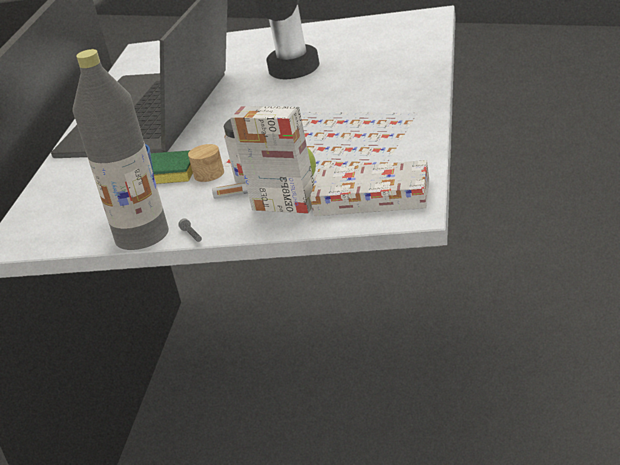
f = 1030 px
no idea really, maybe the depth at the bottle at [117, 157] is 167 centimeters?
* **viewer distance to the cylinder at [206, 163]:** 174 centimeters
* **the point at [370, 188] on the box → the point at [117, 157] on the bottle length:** 38 centimeters
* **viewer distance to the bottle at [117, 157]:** 153 centimeters
